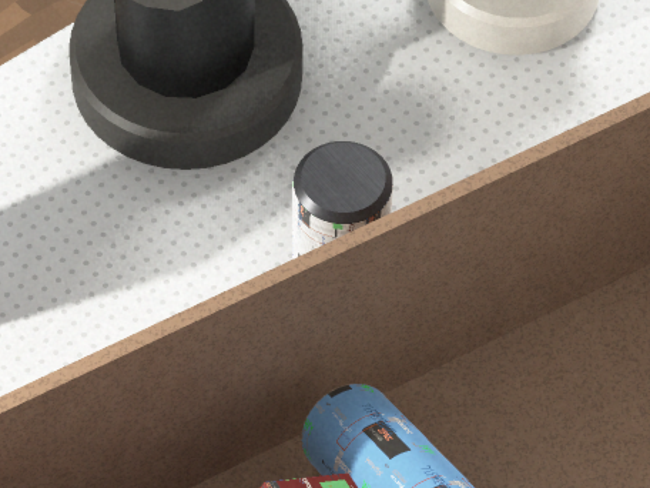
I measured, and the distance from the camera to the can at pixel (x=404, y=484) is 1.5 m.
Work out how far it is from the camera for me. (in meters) 1.5 m
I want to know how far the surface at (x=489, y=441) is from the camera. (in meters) Approx. 1.65 m
